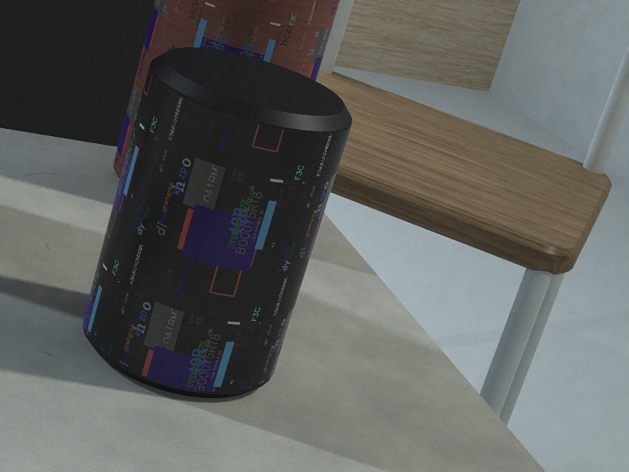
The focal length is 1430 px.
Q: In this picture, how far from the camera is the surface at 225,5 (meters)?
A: approximately 0.638 m
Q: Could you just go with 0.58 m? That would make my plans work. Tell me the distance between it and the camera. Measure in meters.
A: approximately 0.638 m
